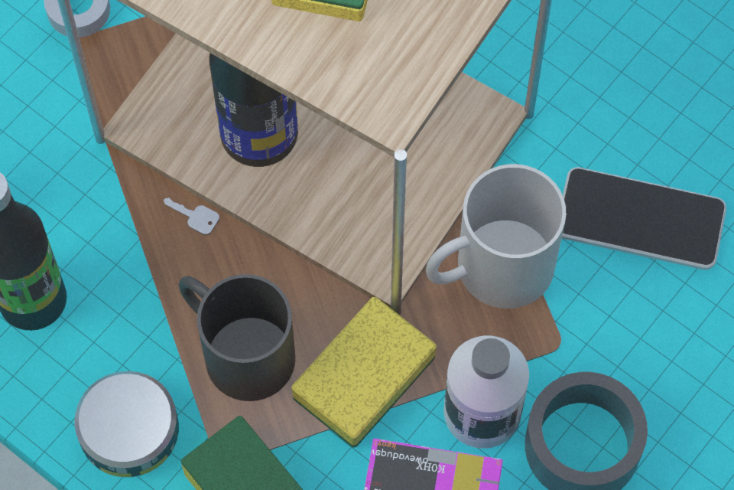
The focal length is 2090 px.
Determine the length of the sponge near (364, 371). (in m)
0.11 m
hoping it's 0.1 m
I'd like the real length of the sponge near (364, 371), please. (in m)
0.11 m
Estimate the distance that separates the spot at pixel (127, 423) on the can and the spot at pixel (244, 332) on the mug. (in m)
0.13 m
